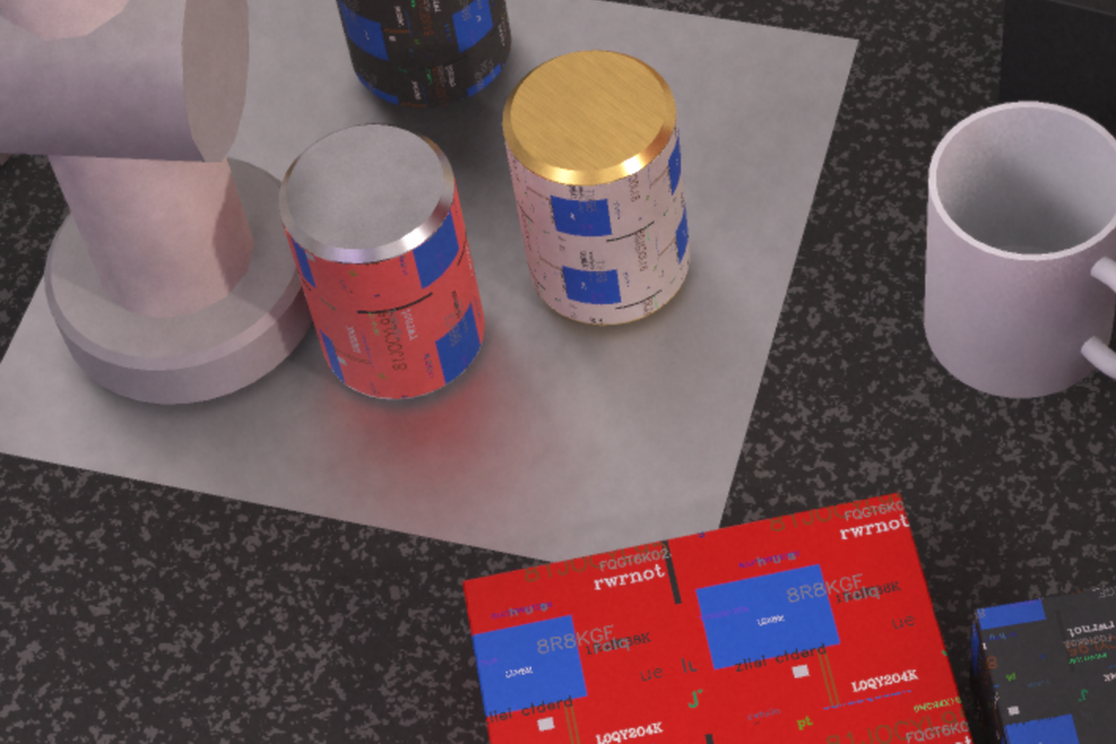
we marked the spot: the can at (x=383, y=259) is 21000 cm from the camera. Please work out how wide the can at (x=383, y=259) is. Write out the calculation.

21000 cm can't be right, so I'll go by the picture.
Distance from the camera: about 107.1 cm
Endpoints: (302, 282), (467, 240)
Size in the image = sqrt((467 - 302)^2 + (282 - 240)^2) = 170 px
Focal length: about 2530 px
Real size = distance from the camera * size in the image / focal length = 107.1 * 170 / 2530 = 7.2 cm
